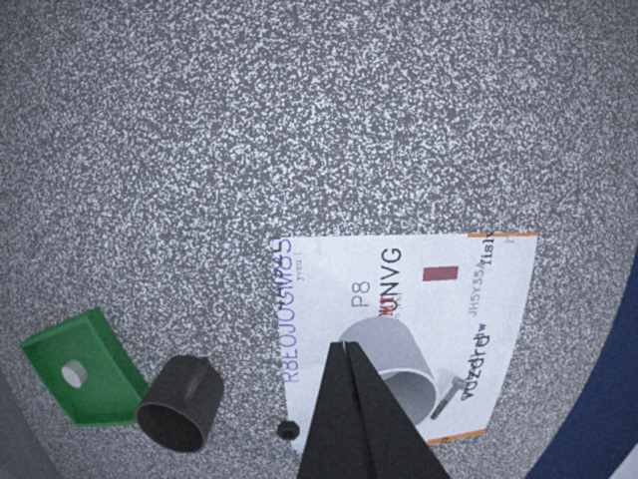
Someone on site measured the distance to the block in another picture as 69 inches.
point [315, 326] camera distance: 12.4 inches
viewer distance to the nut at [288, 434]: 13.7 inches
